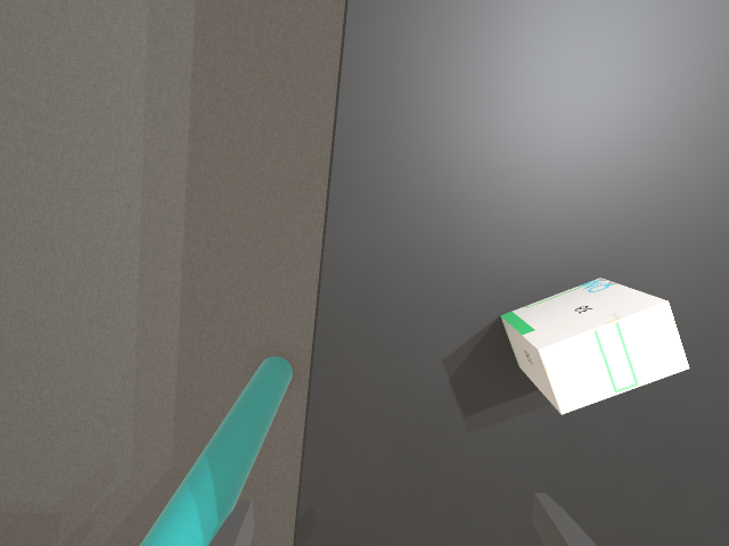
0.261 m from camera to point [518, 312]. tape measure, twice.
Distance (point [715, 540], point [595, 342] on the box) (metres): 0.194
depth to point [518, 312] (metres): 0.261
